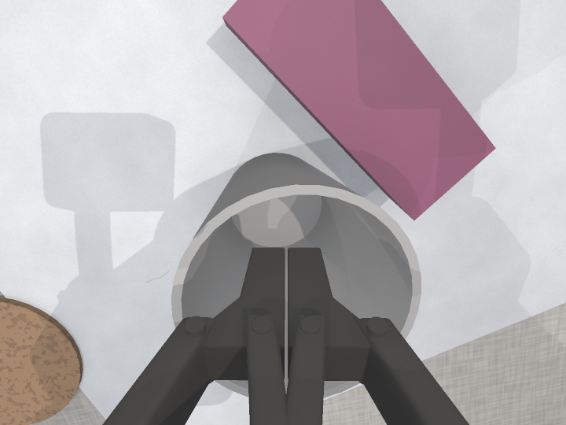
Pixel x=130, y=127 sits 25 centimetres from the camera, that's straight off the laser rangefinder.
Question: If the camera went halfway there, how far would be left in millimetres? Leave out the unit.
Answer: 125

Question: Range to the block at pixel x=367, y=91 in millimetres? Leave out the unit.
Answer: 208

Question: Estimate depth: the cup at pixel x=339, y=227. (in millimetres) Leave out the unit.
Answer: 243

